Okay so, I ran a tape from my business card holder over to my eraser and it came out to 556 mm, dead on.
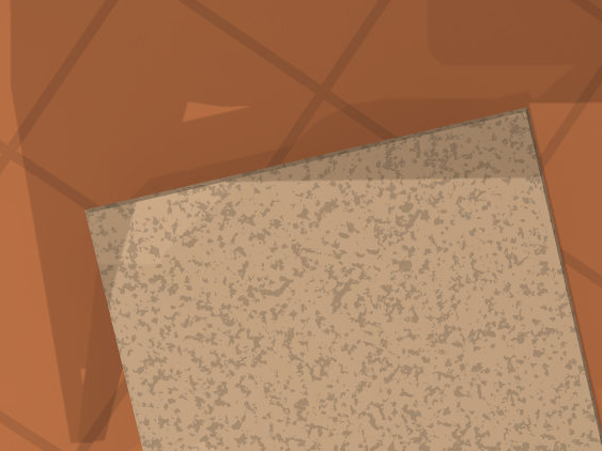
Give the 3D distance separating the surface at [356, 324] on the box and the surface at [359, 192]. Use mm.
23 mm
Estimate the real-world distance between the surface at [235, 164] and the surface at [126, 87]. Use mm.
28 mm
